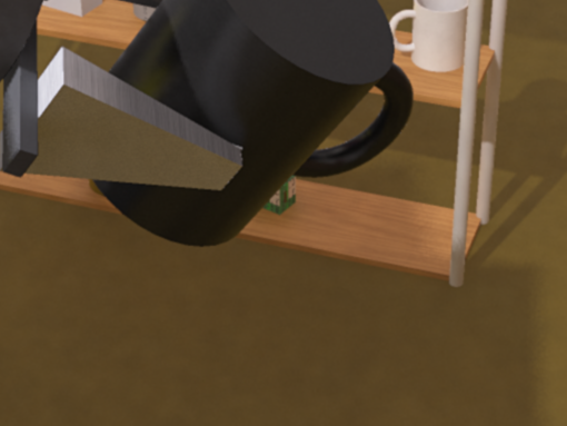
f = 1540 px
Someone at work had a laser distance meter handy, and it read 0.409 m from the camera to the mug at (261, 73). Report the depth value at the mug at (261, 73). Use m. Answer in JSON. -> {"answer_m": 0.409}
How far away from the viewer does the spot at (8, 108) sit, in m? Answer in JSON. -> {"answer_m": 0.393}
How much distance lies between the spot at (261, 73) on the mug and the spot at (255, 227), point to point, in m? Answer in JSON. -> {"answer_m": 1.666}
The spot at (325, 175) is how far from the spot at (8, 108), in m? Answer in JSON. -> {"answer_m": 0.13}
